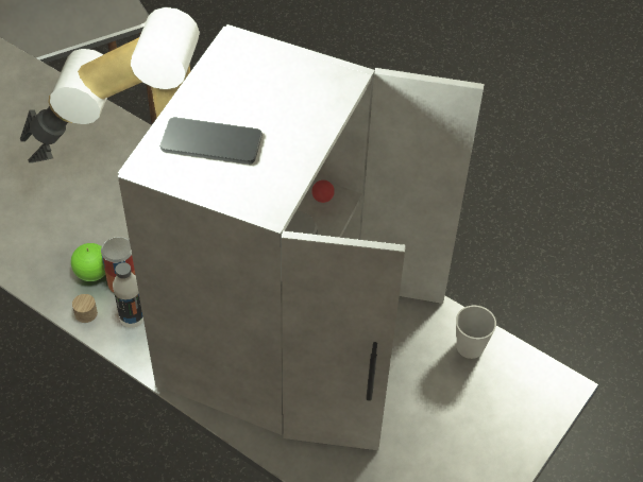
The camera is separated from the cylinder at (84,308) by 2.33 meters.
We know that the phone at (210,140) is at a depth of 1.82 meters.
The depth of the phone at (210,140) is 1.82 meters.
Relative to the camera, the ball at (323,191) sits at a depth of 2.13 meters.
